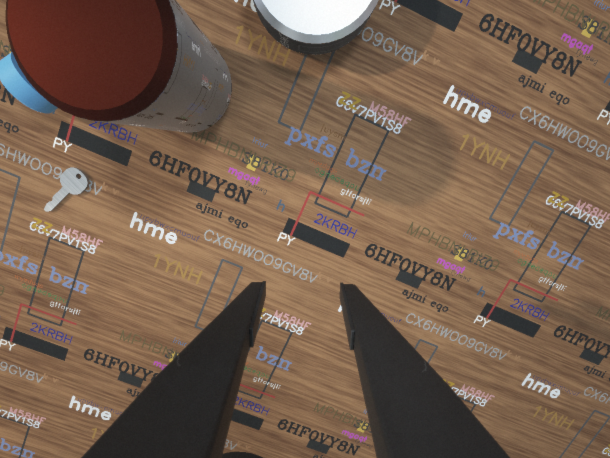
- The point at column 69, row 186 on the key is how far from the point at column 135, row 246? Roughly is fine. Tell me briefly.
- Around 7 centimetres, point to point.
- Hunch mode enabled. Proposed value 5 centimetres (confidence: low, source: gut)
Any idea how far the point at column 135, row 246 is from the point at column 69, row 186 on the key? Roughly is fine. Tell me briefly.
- About 7 centimetres.
